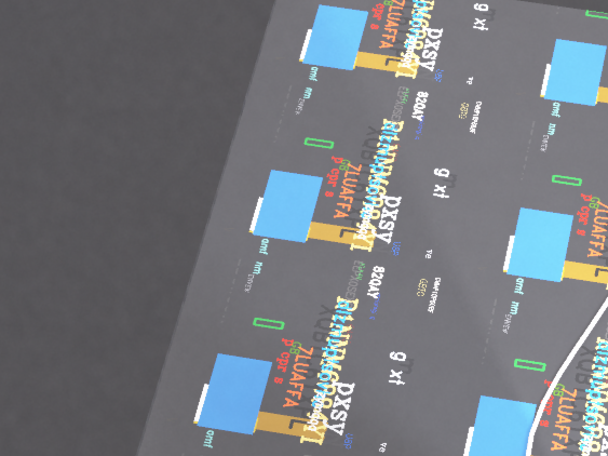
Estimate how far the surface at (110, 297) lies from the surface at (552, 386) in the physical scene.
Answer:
About 1.01 metres.
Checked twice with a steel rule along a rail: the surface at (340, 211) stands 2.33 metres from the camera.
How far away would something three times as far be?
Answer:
6.99 metres.
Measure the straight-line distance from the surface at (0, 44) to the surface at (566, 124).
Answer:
About 1.14 metres.
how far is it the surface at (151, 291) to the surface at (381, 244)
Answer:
About 0.88 metres.
